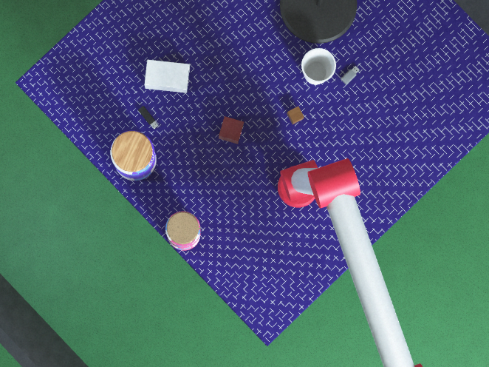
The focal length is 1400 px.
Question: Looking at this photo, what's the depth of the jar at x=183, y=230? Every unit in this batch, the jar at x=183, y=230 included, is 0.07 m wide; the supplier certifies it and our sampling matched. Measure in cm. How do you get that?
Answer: True size = 7.0 cm (your figure)
Opposite edges: (165, 231), (199, 231)
Size in pixels = 199 - 165 = 34 px
Distance = focal length × true size / size in pixels = 1400 × 7.0 / 34 = 288.2 cm
